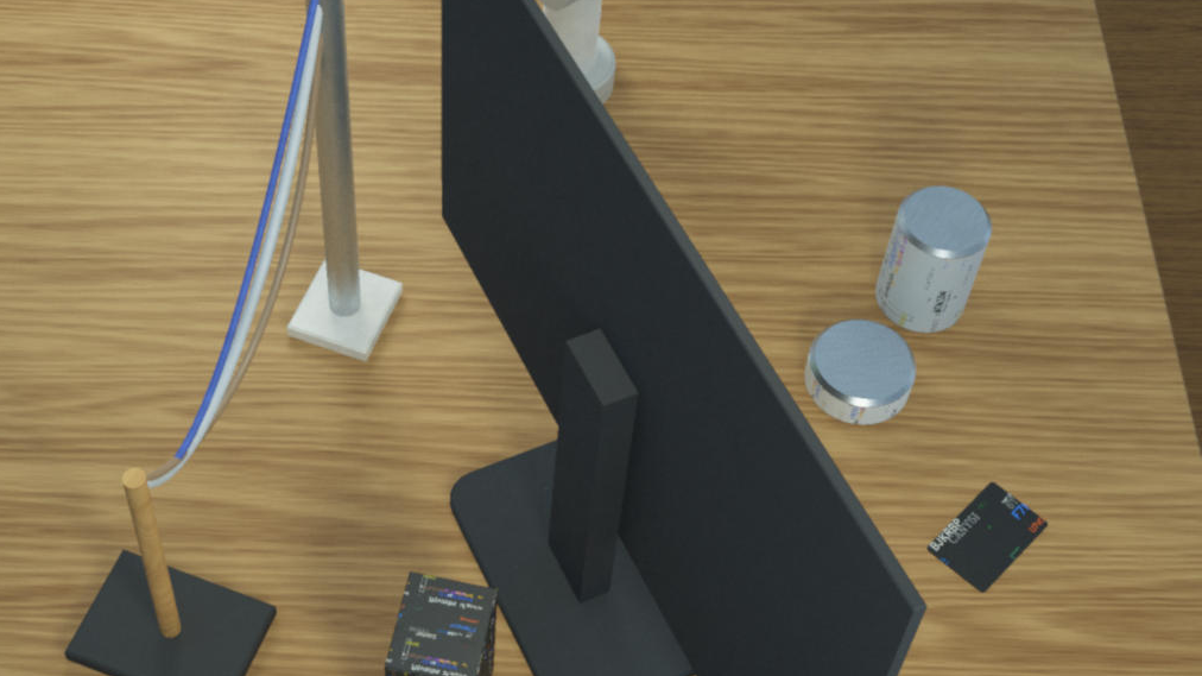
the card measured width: 0.05 metres
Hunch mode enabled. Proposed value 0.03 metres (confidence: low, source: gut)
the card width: 0.05 metres
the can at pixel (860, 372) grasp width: 0.08 metres
